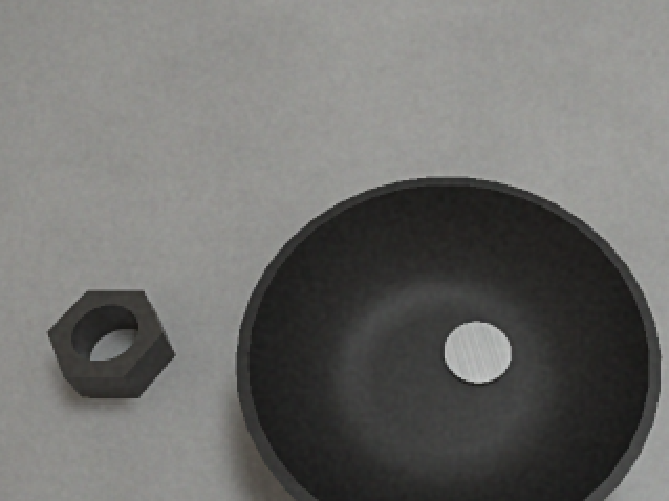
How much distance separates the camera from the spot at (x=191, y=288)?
244 mm
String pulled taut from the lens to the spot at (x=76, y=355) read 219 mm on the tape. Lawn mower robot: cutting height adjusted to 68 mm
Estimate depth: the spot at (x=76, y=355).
219 mm
